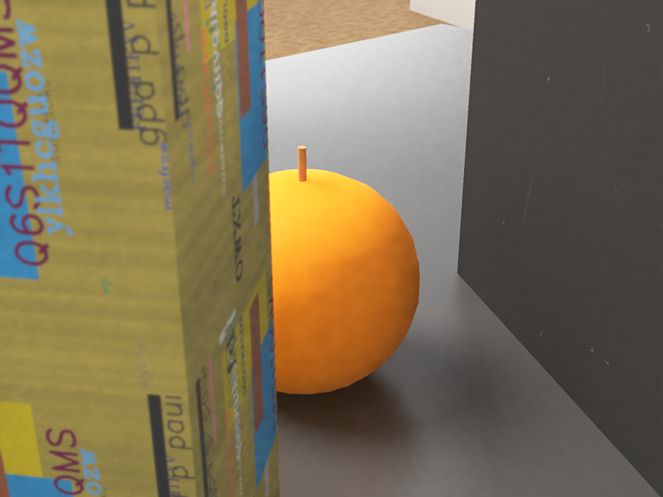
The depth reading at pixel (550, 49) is 263 millimeters.
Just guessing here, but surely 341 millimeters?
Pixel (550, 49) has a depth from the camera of 263 millimeters.
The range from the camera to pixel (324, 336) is 245 millimeters.
